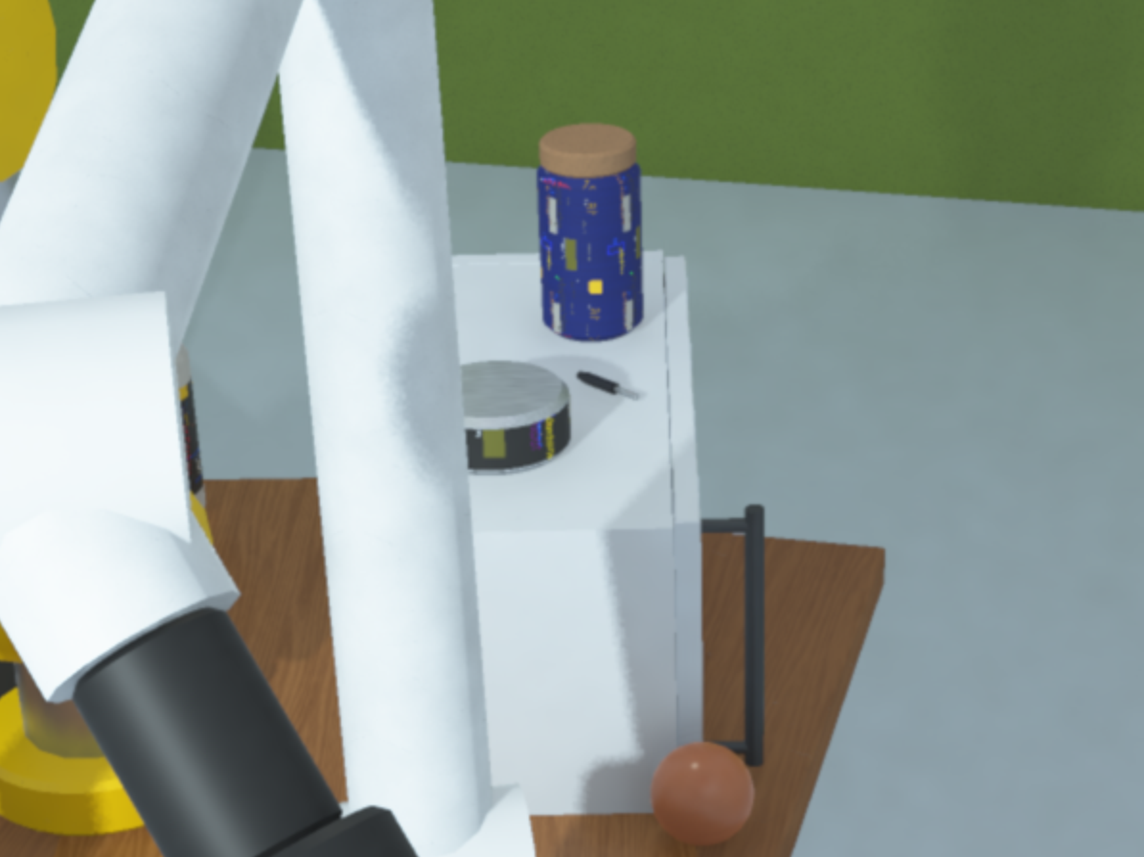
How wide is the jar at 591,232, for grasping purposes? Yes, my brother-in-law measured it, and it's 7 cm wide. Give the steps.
Physical size = 7.0 cm (from the question)
No estimate is needed, so the answer is 7.0 cm.
